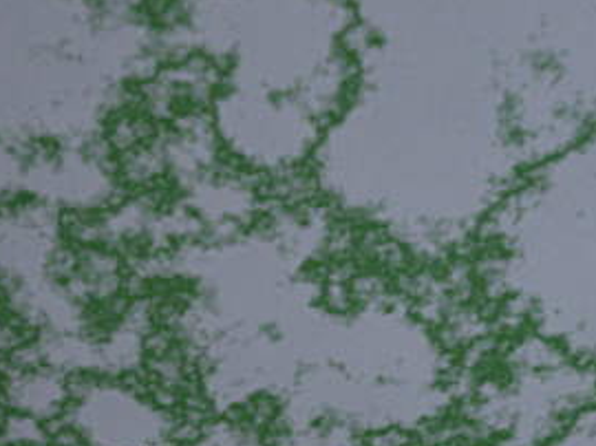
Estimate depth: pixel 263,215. 23.8 centimeters.
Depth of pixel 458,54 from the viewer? 22.8 centimeters.
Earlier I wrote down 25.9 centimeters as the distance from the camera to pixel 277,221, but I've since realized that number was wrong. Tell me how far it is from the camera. 23.9 centimeters.
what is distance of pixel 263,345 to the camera 25.6 centimeters.
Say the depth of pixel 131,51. 21.2 centimeters.
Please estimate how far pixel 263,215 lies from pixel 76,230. 5 centimeters.
